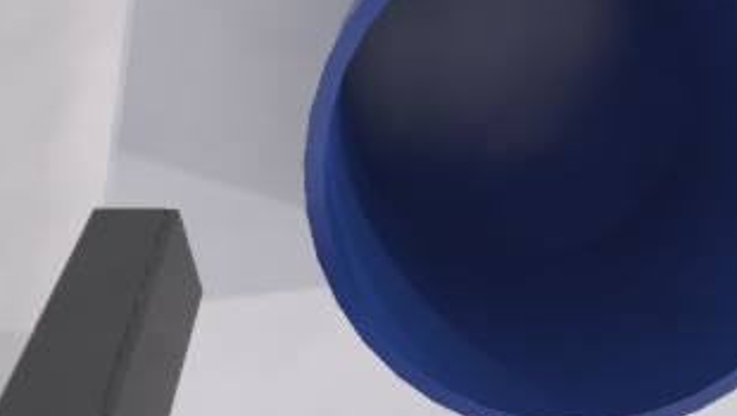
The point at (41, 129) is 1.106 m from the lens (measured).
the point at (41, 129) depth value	1.106 m.
